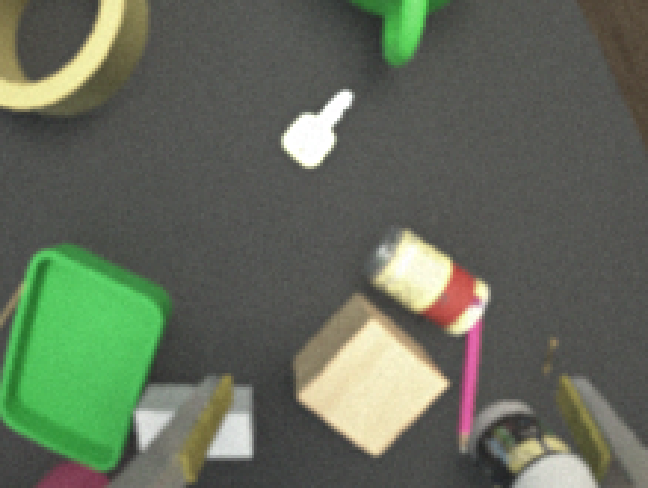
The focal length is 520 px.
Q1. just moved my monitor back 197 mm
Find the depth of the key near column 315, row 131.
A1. ~274 mm

